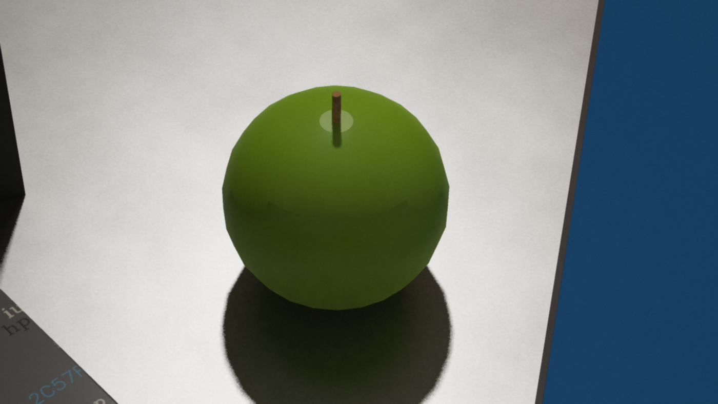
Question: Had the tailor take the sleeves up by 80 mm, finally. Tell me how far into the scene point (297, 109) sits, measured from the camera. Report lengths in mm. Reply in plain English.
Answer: The distance from the camera to point (297, 109) is 509 mm.

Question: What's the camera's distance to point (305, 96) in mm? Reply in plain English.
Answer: The depth of point (305, 96) is 515 mm.

